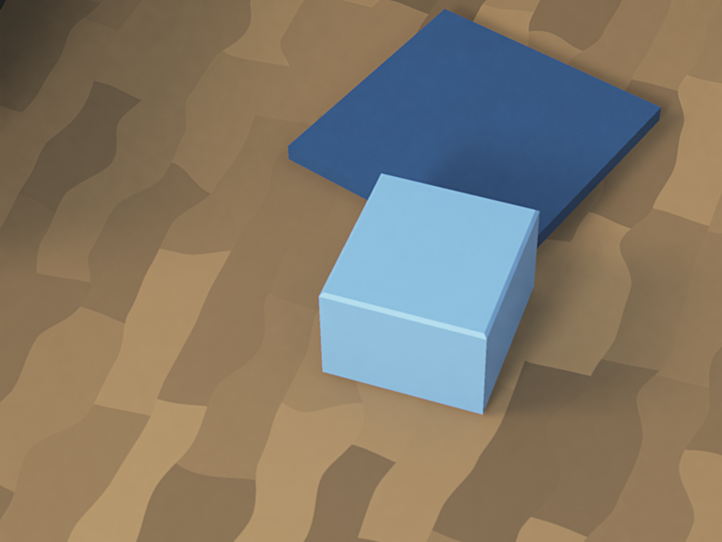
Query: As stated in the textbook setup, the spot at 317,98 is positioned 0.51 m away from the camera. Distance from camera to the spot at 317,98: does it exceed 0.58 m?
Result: no
